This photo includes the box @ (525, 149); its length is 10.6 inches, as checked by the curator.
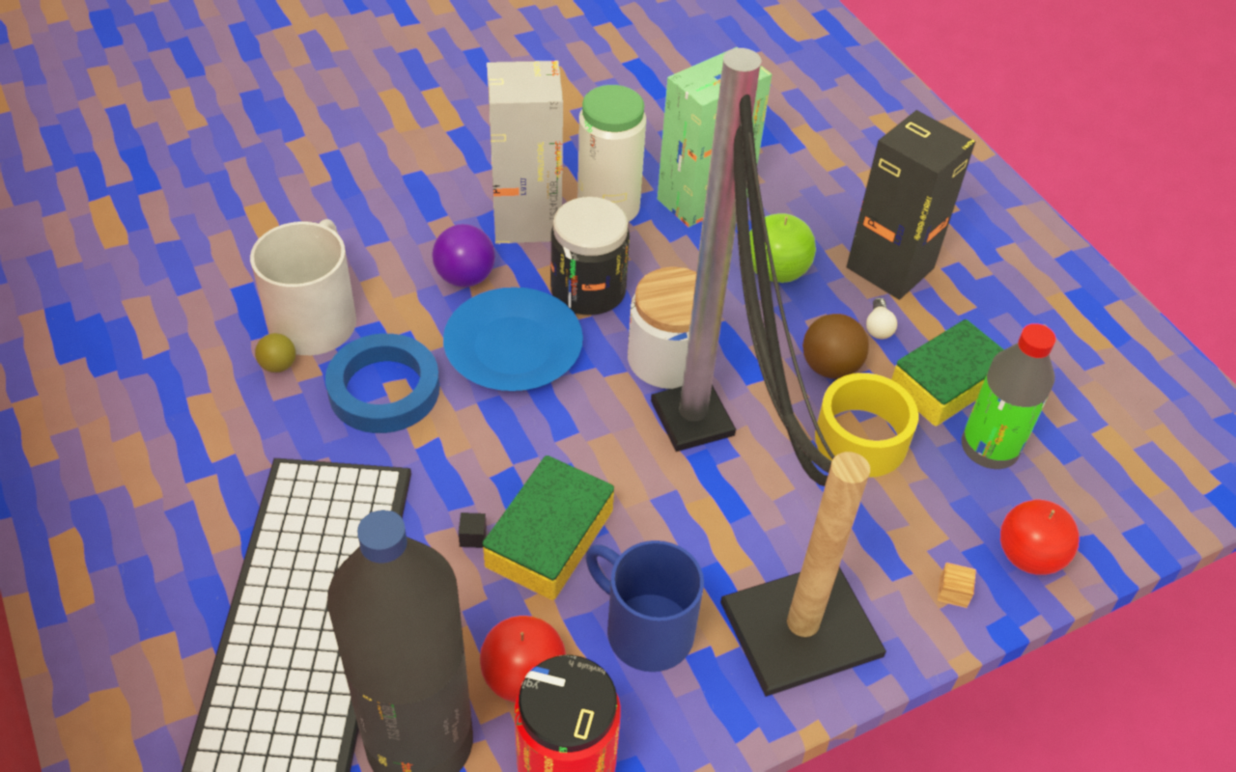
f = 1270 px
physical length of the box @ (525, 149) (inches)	10.6
